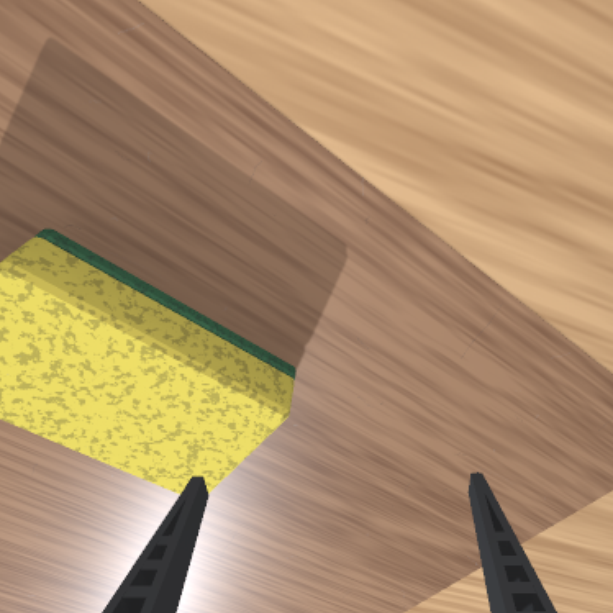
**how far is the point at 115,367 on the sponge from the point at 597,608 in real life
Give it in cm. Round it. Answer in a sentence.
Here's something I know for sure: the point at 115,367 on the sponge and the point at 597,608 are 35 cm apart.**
It comes to 35 cm.

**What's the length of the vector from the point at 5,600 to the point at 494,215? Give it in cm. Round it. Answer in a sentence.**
I get 38 cm.

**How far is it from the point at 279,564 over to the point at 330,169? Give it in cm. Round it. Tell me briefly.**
Straight line: 25 cm.

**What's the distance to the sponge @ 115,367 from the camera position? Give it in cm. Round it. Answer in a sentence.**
The camera is 18 cm from the sponge @ 115,367.

